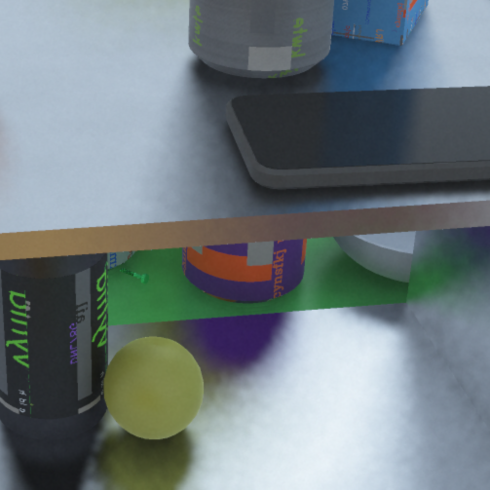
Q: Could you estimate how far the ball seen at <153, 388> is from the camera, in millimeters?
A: 594
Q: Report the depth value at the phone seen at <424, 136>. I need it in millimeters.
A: 425
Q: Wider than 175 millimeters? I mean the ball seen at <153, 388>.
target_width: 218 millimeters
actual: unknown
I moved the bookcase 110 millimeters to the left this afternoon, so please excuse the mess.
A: no
